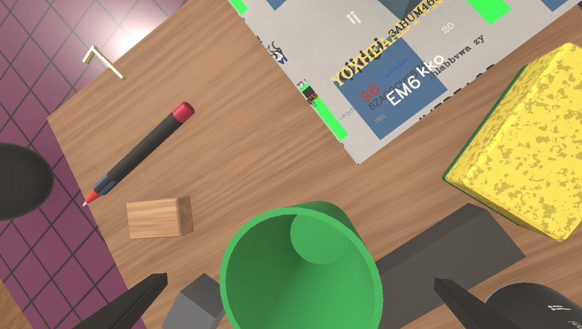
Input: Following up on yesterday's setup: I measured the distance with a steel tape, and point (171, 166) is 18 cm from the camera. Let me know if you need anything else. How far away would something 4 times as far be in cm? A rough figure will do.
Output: 72 cm
